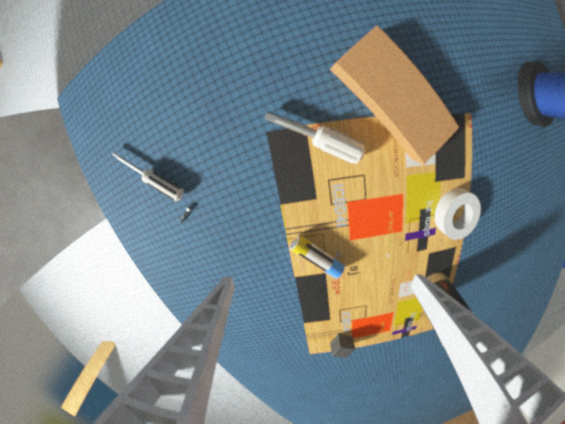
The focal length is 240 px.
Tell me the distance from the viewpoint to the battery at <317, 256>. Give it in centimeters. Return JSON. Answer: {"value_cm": 24.6}
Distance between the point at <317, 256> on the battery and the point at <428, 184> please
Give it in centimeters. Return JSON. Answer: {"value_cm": 14.7}
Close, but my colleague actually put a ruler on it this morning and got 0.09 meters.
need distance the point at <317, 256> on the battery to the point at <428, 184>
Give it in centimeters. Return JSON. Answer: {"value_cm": 9}
